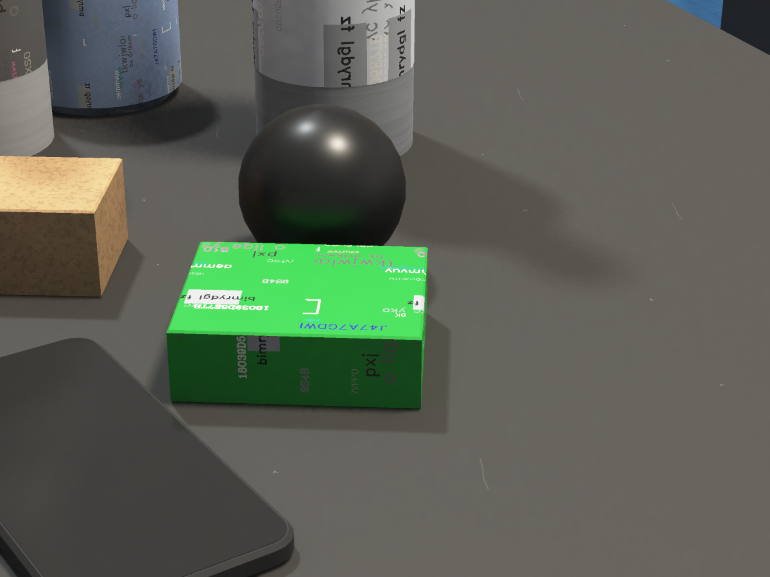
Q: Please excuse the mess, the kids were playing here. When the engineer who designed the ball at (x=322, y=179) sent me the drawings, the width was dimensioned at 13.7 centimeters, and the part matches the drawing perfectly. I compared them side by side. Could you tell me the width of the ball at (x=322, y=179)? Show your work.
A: Real size ≈ 13.7 cm (as stated)
There's nothing to calculate: the width is 13.7 cm.
